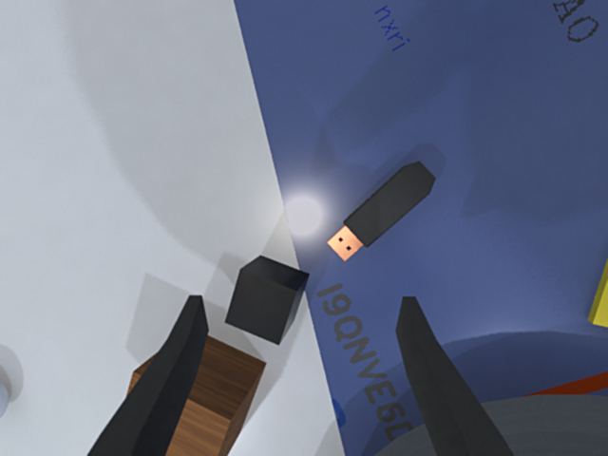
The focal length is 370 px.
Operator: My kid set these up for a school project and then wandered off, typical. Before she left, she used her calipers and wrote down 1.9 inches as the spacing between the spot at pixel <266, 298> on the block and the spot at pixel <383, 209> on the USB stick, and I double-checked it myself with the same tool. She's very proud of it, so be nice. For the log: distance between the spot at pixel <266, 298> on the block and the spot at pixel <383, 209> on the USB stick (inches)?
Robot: 1.9 inches
